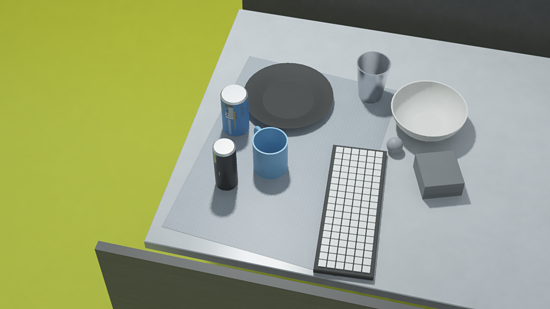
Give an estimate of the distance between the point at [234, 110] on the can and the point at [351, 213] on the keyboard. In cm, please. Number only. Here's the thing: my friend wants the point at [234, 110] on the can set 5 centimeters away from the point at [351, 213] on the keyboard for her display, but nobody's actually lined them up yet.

37

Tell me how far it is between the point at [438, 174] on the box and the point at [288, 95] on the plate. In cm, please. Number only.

45

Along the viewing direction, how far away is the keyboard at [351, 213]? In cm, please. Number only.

193

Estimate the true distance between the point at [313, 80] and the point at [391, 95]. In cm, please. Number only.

20

